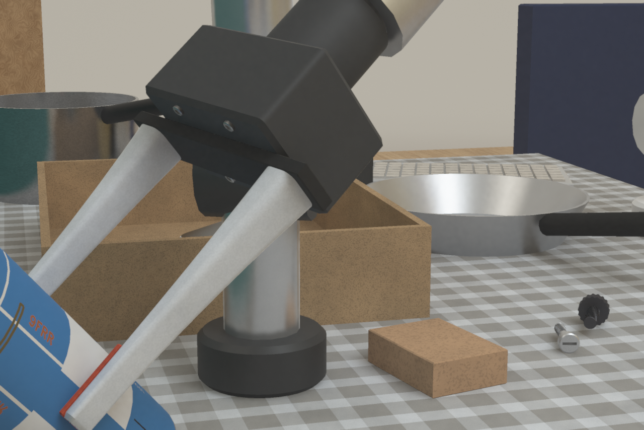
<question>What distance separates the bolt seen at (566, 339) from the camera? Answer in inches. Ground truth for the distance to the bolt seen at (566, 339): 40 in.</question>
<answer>40 in</answer>
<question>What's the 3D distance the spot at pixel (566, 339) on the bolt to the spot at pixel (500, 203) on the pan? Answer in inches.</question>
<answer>22.9 in</answer>
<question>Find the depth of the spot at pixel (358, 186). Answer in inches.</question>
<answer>52 in</answer>
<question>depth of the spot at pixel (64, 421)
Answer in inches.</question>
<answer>19 in</answer>
